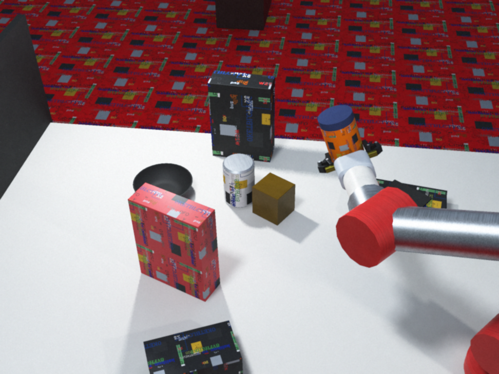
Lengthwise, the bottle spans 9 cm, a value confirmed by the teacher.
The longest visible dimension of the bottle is 9 cm.
